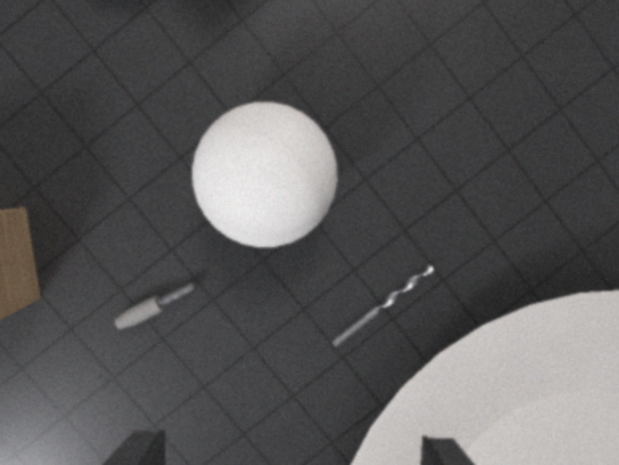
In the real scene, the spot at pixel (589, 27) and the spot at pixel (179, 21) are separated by 18.2 cm, point to point.
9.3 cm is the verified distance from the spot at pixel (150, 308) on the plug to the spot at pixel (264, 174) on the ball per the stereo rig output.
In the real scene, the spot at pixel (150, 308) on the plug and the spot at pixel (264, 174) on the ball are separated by 9.3 cm, point to point.
